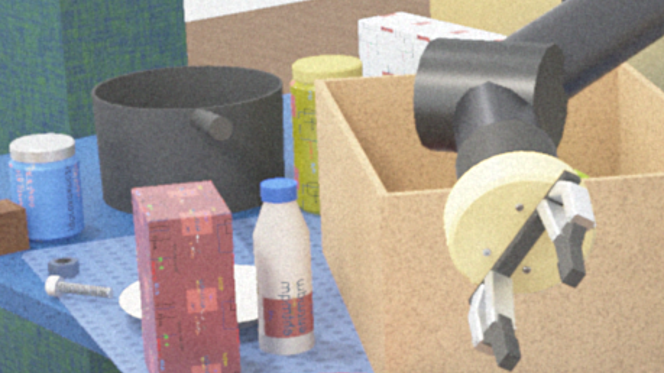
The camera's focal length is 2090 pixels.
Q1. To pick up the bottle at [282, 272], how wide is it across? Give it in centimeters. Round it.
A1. 5cm wide.

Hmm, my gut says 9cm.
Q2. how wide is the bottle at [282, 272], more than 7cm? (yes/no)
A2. no

